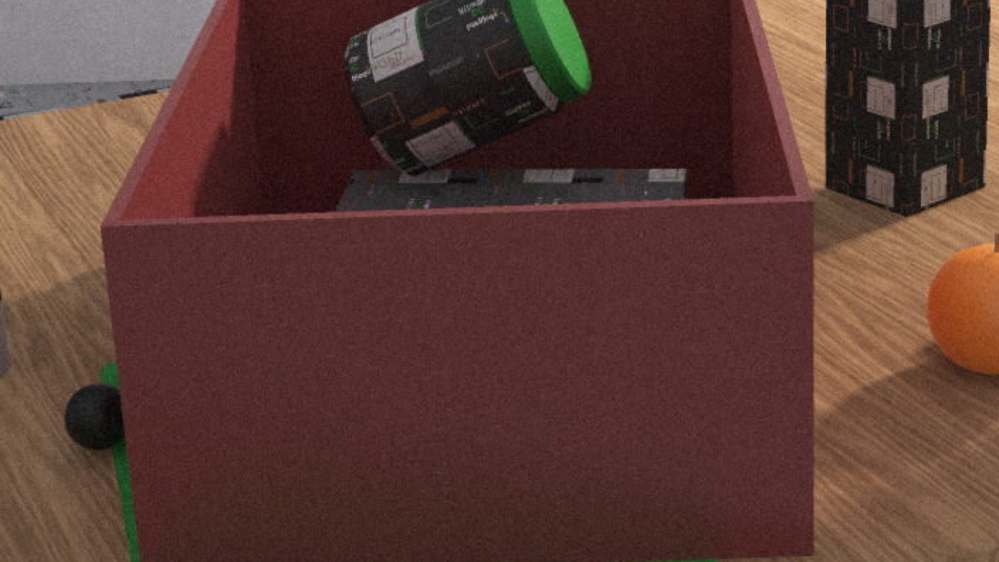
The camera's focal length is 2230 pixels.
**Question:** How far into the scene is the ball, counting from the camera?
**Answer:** About 1095 millimeters

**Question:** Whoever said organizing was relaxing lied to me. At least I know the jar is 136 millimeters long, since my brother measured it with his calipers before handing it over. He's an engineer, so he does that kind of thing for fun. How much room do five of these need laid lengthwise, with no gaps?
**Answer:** 680 millimeters

